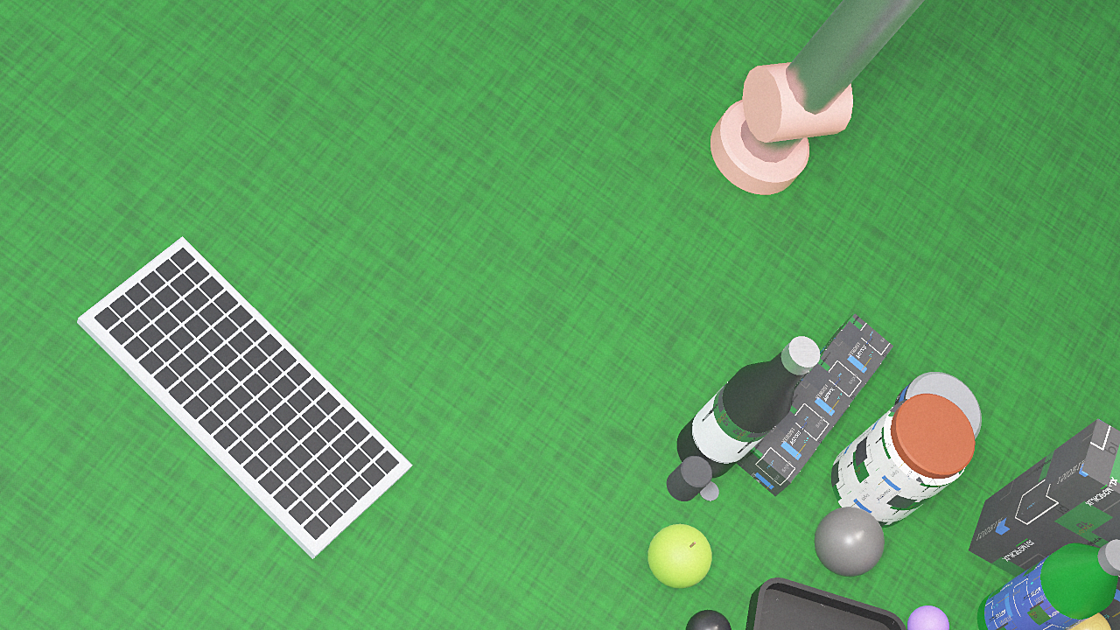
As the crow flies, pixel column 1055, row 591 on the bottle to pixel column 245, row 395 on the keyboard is 0.76 meters.
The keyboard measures 0.13 meters across.
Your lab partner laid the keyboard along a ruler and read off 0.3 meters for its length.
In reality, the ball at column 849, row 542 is 0.07 meters wide.
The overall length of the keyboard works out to 0.3 meters.
